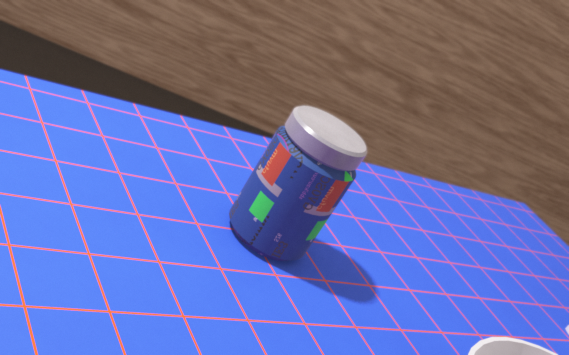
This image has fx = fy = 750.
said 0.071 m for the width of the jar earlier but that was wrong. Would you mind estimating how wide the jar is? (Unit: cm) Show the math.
Distance ≈ 49.6 cm
Endpoints: (259, 160), (334, 210)
Apparent size = √((334 − 259)² + (210 − 160)²) = 90 px
Physical size = distance × apparent size / focal length = 49.6 × 90 / 750 = 6.0 cm
